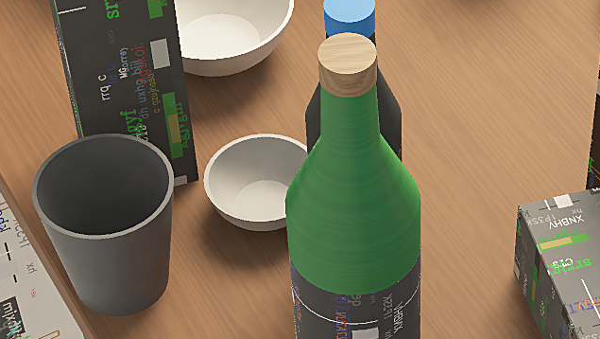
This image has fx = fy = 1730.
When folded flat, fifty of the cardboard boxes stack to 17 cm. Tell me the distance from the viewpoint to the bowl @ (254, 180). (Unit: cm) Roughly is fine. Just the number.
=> 123
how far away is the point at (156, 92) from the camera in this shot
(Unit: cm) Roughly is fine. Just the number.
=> 116
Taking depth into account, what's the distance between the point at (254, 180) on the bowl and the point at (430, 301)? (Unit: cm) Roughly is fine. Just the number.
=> 16
